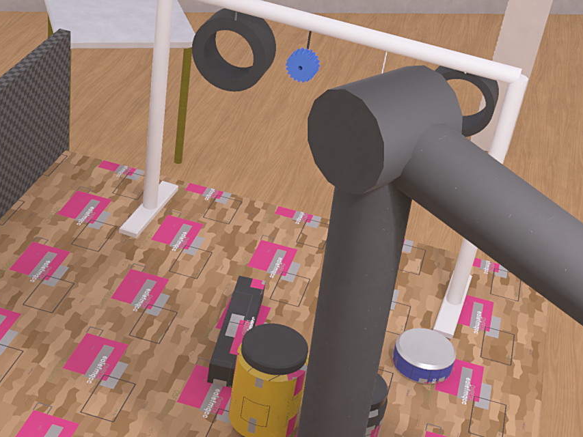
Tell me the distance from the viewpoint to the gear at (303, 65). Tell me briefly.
Around 1407mm.
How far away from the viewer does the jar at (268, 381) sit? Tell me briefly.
Depth: 1207mm.
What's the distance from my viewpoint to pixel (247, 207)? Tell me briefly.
1705mm.
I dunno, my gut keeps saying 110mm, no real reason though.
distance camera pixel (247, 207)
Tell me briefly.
Approximately 1705mm.
